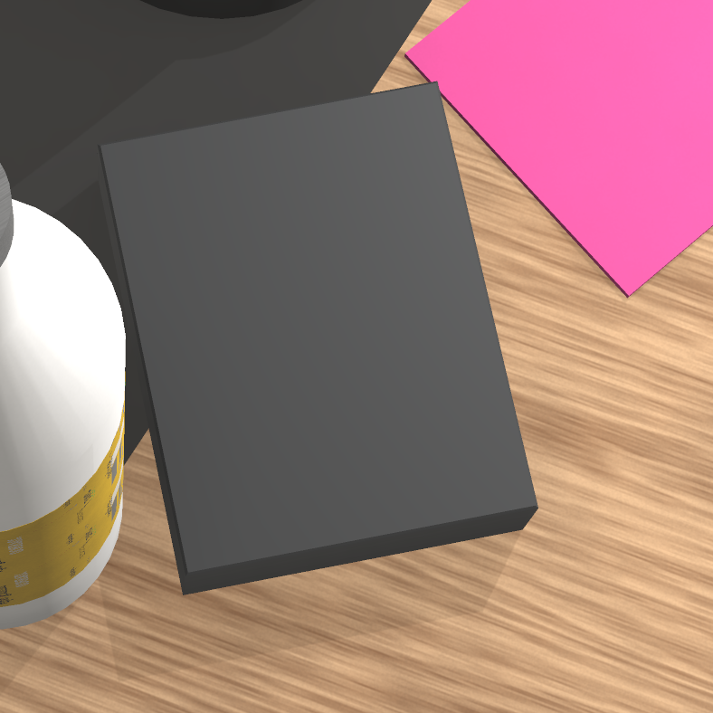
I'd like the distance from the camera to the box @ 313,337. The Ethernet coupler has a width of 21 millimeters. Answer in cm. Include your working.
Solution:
Physical size ≈ 10.4 cm
Edge pixels: (138, 372), (489, 300)
Size in the image = √((489 − 138)² + (372 − 300)²) = 358 px
Focal length ≈ 2880 px
Depth = focal length × physical size ÷ size in the image = 2880 × 10.4 ÷ 358 = 83.7 cm
